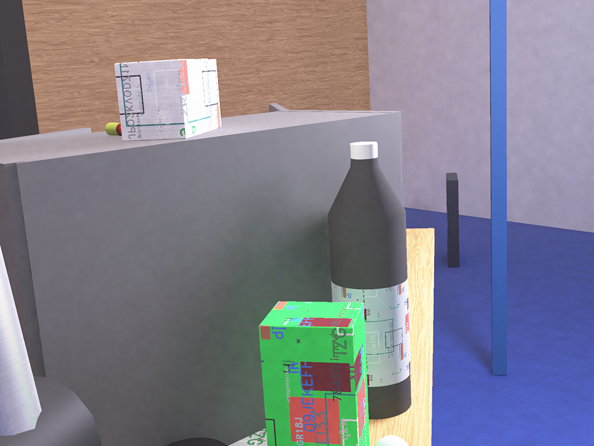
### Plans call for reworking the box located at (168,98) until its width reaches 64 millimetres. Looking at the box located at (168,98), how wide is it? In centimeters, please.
7.8 cm

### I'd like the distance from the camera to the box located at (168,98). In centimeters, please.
74.6 cm

